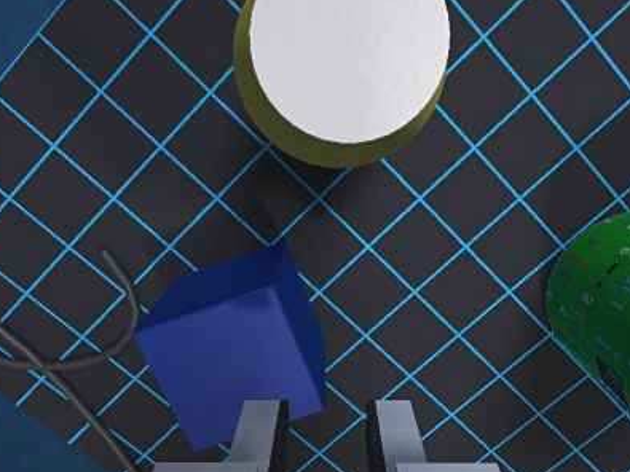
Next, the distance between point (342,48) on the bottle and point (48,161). 16.9cm
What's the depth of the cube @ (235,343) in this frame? 16cm
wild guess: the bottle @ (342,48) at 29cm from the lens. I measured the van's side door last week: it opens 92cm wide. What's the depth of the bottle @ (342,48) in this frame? 6.9cm
